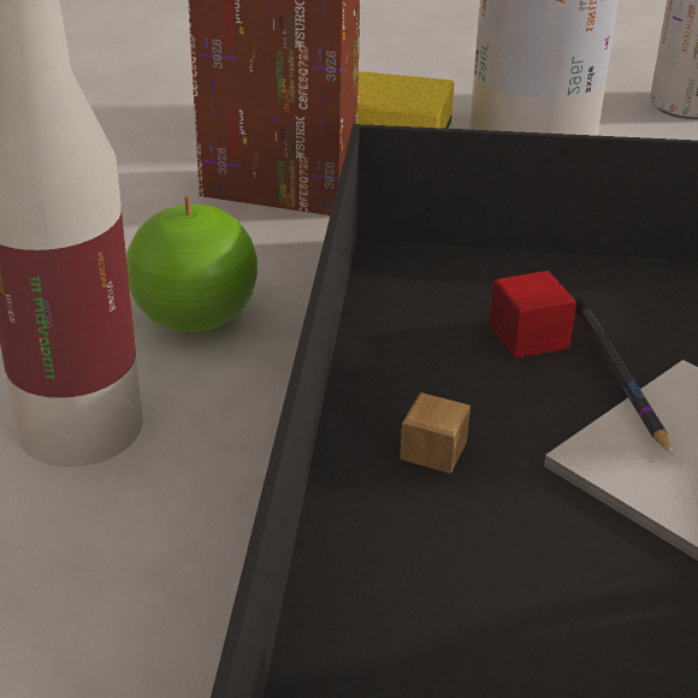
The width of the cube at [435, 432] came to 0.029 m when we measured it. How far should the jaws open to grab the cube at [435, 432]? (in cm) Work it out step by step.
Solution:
Actual size ≈ 2.9 cm, as given
So the width is 2.9 cm.
